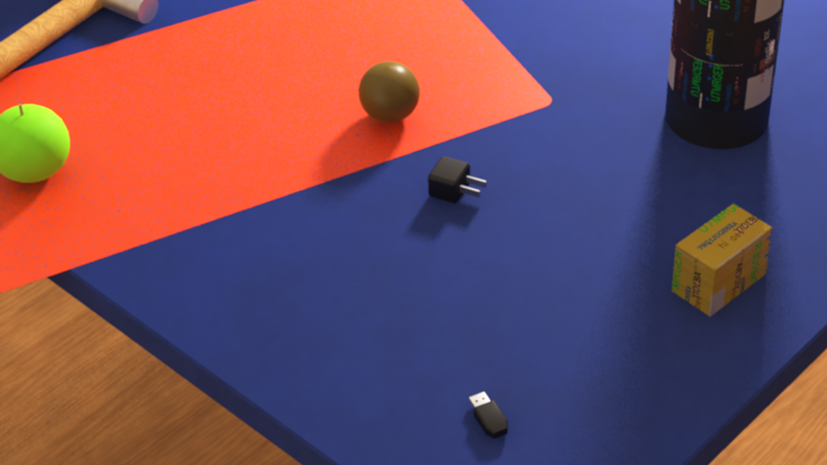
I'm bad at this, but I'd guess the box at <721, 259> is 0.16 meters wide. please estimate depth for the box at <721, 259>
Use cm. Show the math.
Real size ≈ 6.1 cm
Opposite edges: (698, 228), (745, 289)
Size in the image = sqrt((745 - 698)^2 + (289 - 228)^2) = 77 px
Focal length ≈ 1770 px
Depth = focal length * real size / size in the image = 1770 * 6.1 / 77 = 140.2 cm
